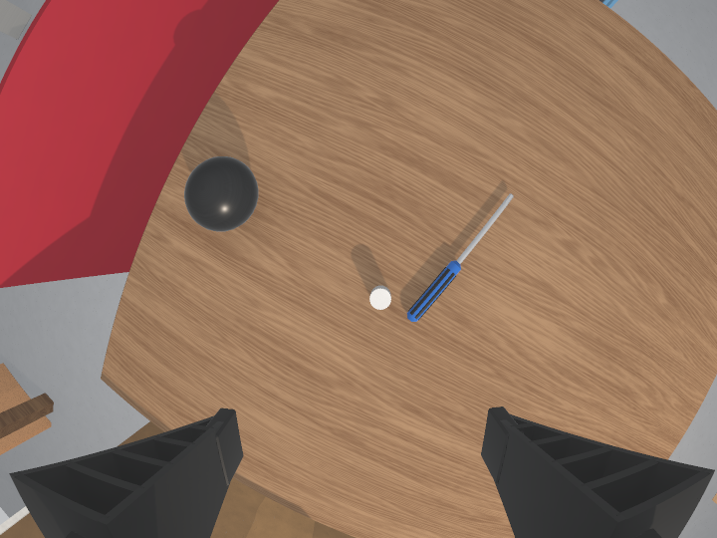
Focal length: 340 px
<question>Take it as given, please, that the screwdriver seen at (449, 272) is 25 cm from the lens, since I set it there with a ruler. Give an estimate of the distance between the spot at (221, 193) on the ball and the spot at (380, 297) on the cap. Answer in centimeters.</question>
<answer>13.3</answer>
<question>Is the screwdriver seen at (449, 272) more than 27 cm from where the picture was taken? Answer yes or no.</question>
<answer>no</answer>
